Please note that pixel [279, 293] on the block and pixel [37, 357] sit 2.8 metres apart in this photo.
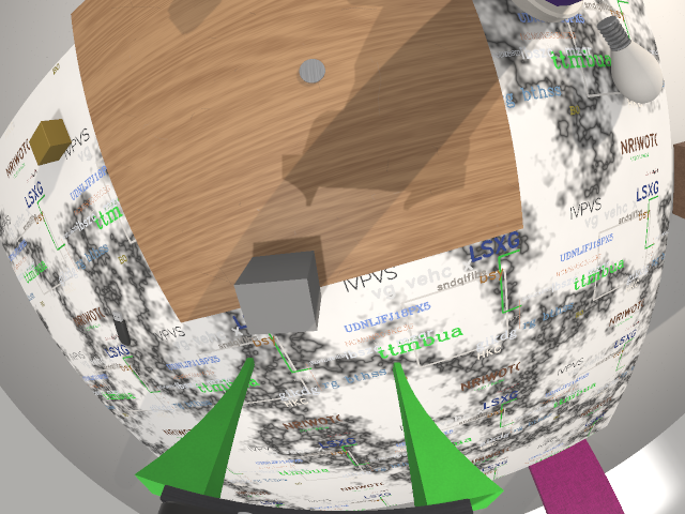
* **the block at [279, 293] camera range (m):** 0.244
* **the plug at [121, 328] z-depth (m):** 0.33
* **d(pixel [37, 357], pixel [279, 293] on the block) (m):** 2.8
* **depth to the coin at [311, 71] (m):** 0.223
